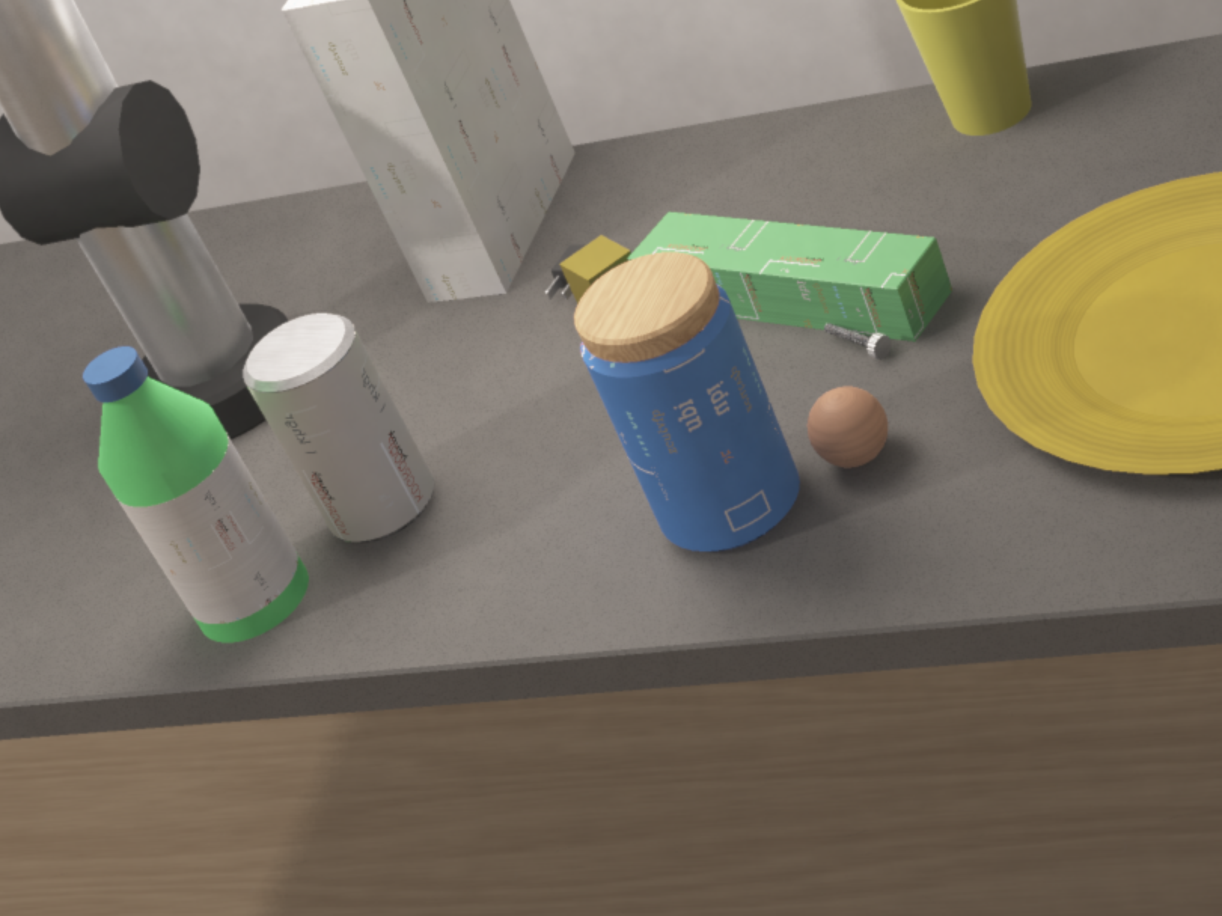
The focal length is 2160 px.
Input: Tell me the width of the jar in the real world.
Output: 7.7 cm
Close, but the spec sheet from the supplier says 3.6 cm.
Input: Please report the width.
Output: 3.6 cm
